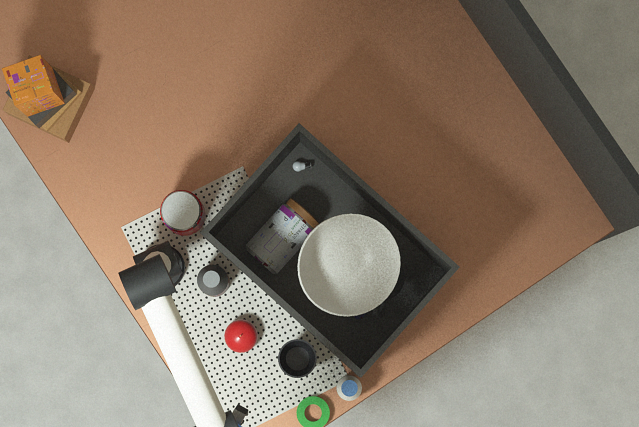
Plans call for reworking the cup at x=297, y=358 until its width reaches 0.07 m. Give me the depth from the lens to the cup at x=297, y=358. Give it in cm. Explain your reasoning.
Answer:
Physical size ≈ 7.0 cm
Edge pixels: (278, 358), (316, 358)
Size in the image = 316 - 278 = 38 px
Focal length ≈ 2450 px
Depth = focal length · physical size / size in the image = 2450 · 7.0 / 38 = 451.3 cm
